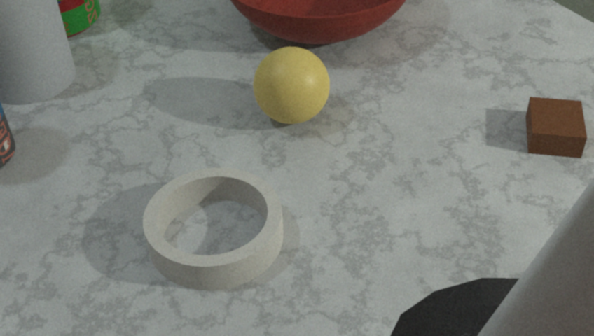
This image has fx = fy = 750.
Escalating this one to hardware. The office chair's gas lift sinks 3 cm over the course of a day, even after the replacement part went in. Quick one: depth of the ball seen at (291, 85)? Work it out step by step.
Physical span ≈ 6.0 cm
Endpoints: (253, 85), (328, 85)
Apparent span = 328 − 253 = 75 px
Distance = focal length × physical span ÷ apparent span = 750 × 6.0 ÷ 75 = 60.0 cm
